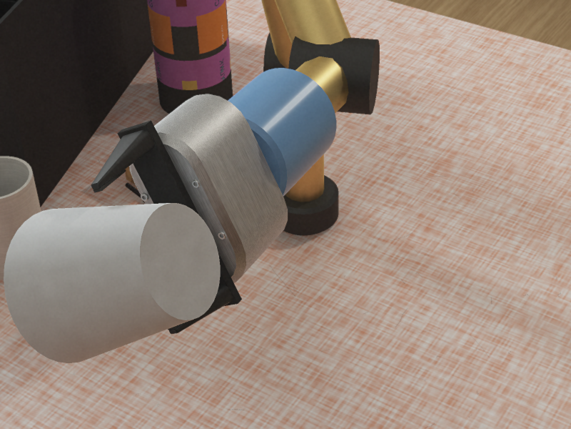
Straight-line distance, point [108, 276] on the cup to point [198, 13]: 71 cm.
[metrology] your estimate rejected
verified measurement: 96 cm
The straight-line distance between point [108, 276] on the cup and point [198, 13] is 96 cm.
